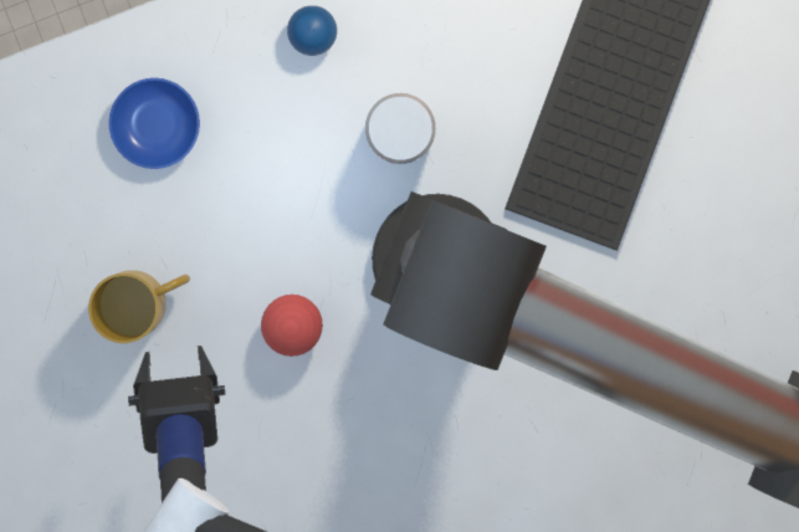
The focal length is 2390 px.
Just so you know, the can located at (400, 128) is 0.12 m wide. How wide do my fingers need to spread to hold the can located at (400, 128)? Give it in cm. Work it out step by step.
Actual size = 12.0 cm (your figure)
There's nothing to calculate: the width is 12.0 cm.
